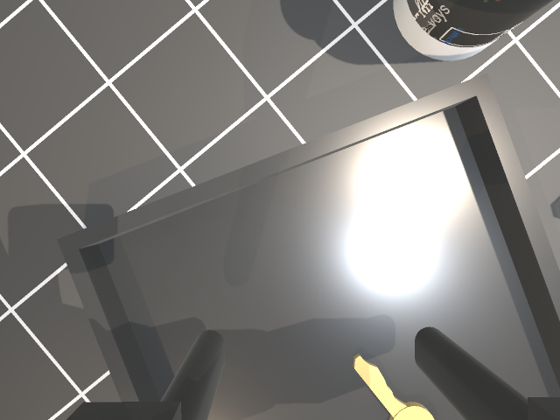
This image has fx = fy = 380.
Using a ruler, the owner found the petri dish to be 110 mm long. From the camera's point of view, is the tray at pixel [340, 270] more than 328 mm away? No.
